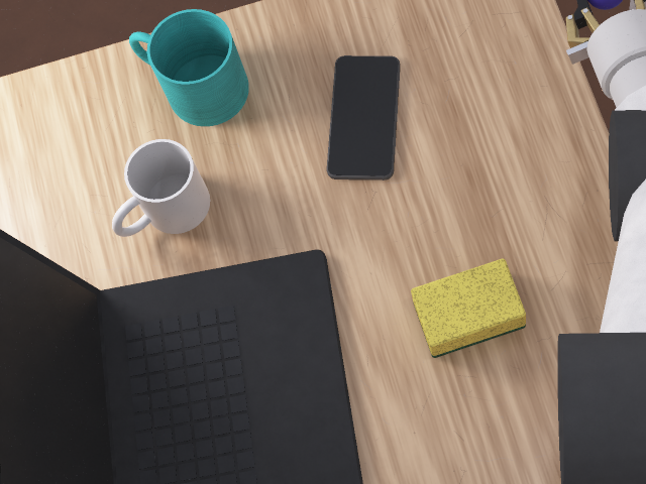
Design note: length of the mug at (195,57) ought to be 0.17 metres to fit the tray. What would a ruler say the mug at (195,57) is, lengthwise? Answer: 0.12 metres
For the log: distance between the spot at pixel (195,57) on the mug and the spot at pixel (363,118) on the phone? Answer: 0.2 metres
